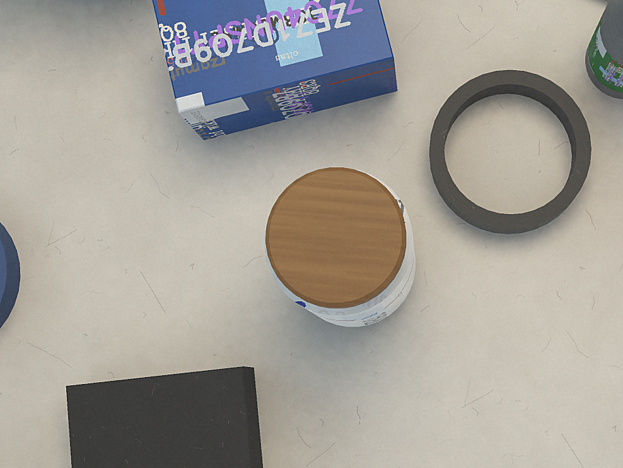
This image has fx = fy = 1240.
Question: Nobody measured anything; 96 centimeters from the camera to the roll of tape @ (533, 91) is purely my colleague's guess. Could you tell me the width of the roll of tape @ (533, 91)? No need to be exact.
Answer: Around 9 centimeters, I'd say.

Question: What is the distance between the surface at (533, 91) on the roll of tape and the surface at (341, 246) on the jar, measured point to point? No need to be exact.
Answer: My estimate is 19 centimeters.

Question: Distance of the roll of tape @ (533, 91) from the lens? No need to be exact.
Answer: The depth is 72 centimeters.

